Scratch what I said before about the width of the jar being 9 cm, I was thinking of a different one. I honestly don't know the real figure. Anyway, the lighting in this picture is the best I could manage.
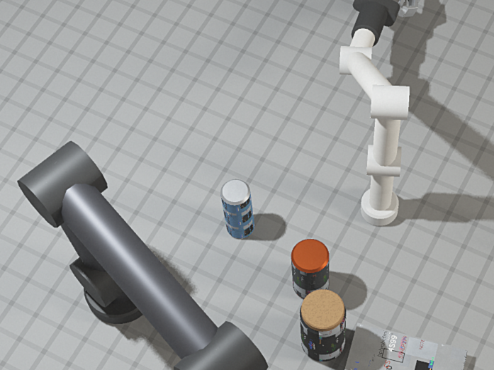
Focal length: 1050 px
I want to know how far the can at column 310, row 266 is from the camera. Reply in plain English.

Looks like 180 cm.

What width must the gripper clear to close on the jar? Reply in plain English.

Looks like 7 cm.

